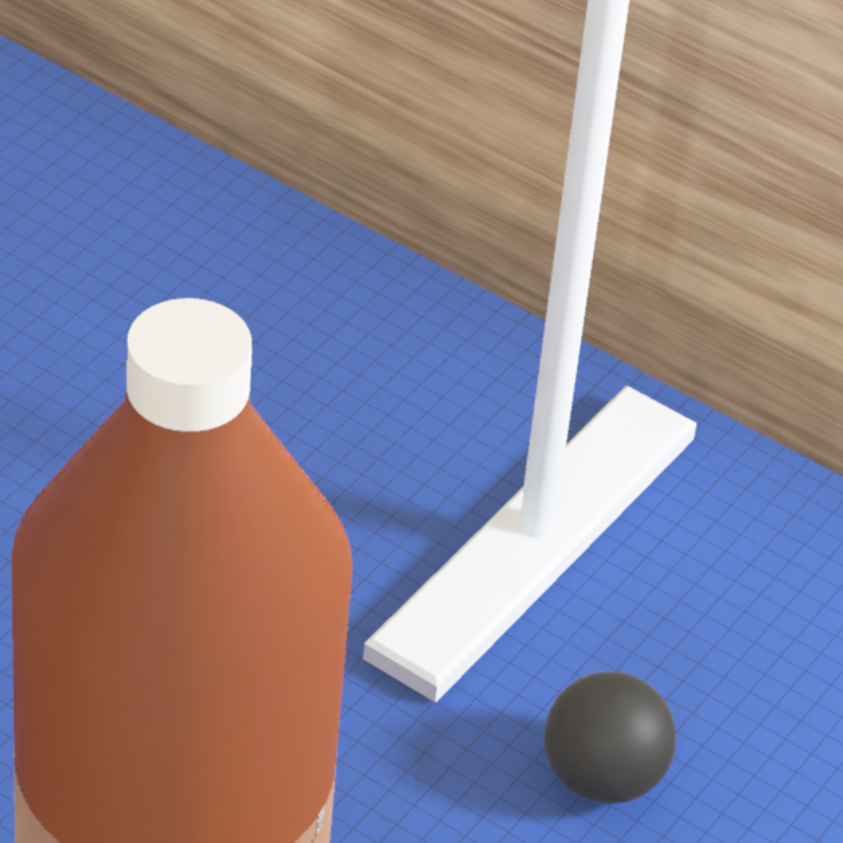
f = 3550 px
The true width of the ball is 4.2 cm.
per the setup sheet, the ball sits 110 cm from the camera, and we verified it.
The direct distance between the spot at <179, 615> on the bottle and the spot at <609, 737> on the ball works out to 28.4 cm.
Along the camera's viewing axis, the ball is 110 cm out.
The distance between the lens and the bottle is 85.4 cm.
